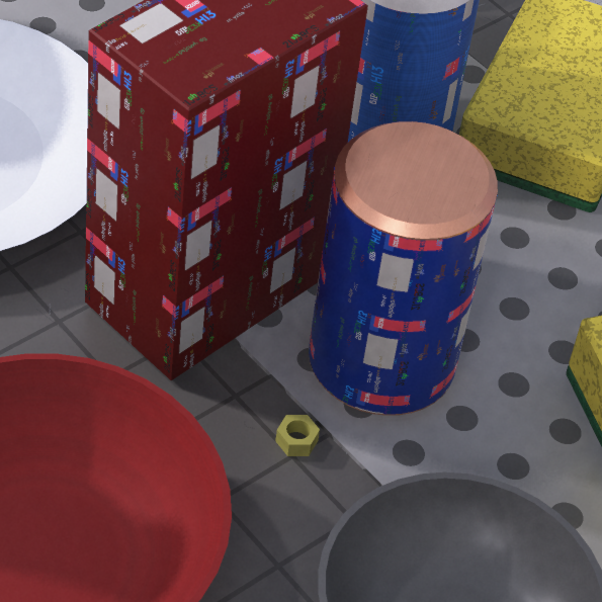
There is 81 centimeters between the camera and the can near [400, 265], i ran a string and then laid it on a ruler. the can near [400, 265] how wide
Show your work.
Depth = 81.0 cm (as stated)
Edge pixels: (323, 251), (475, 285)
Size in the image = sqrt((475 - 323)^2 + (285 - 251)^2) = 156 px
Focal length: about 1950 px
Real size = depth * size in the image / focal length = 81.0 * 156 / 1950 = 6.5 cm
